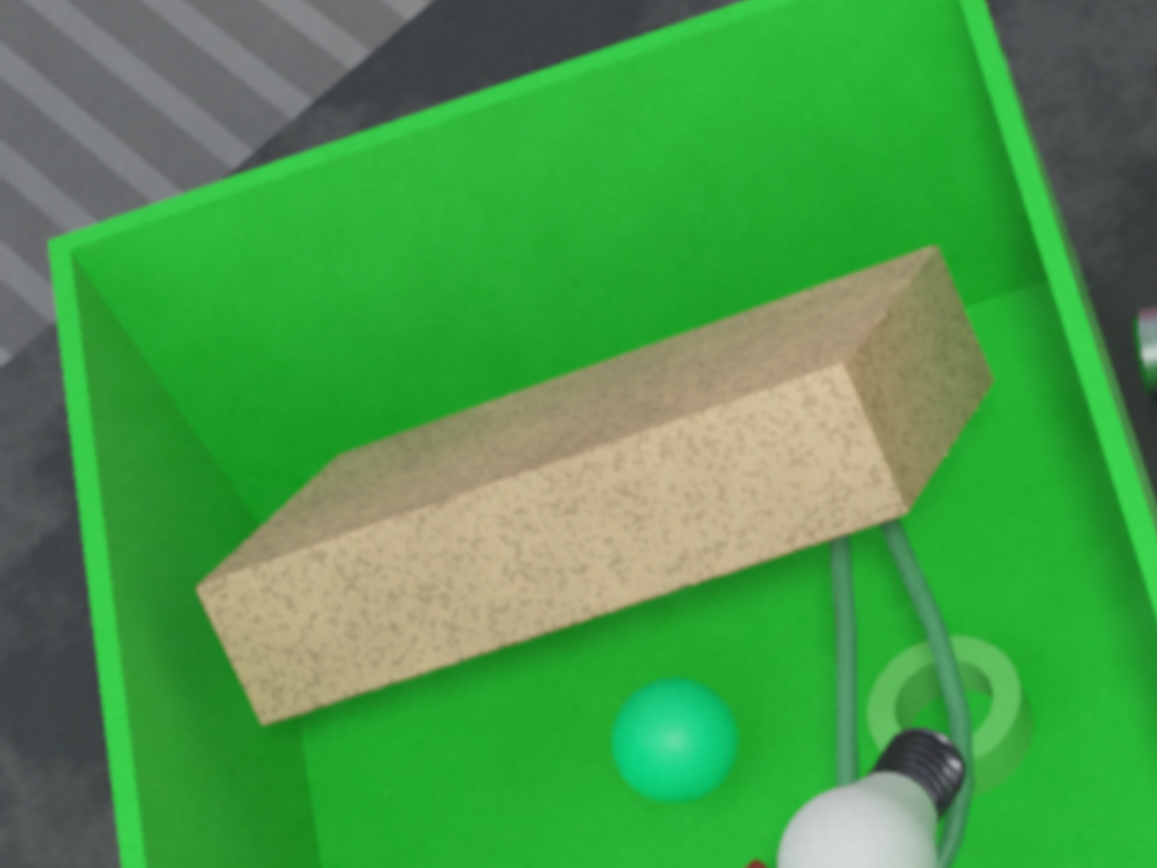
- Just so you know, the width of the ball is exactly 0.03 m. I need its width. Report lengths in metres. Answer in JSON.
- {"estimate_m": 0.03}
